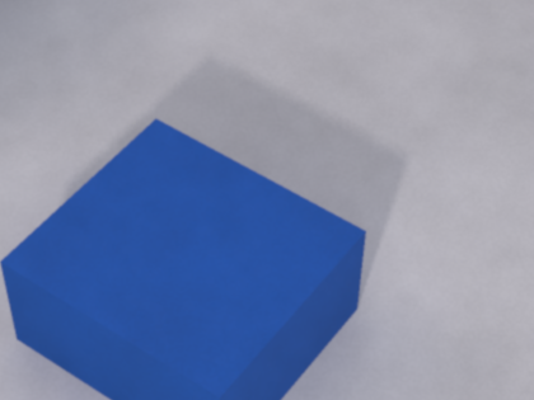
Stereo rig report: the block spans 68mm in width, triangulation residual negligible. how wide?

68mm

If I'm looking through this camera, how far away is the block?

298mm

